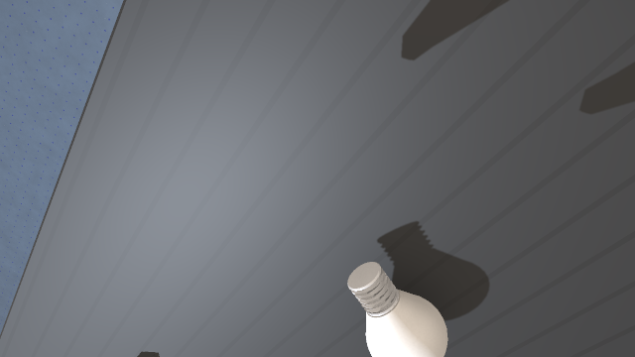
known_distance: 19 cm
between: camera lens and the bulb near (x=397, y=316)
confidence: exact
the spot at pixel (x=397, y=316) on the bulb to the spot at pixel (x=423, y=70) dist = 10 cm
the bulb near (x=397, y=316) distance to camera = 19 cm
